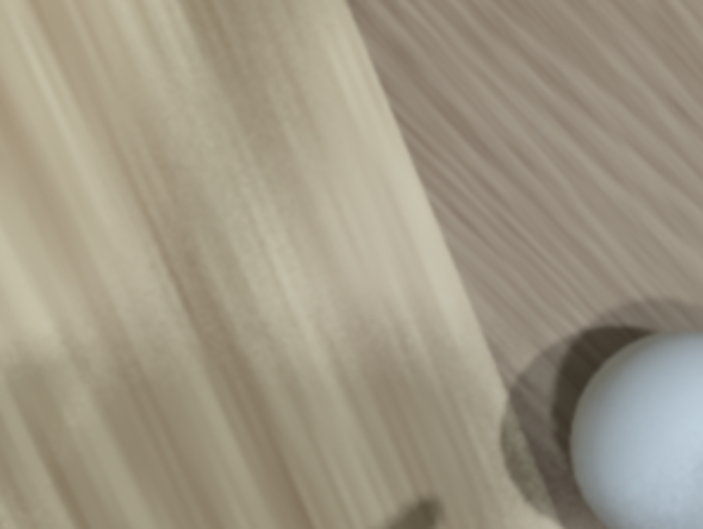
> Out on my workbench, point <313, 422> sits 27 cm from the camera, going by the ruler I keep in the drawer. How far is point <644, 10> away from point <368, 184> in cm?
8 cm
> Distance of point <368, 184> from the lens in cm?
That's 27 cm.
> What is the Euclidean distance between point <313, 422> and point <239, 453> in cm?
Straight line: 2 cm.
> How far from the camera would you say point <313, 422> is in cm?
27 cm, as you mentioned.
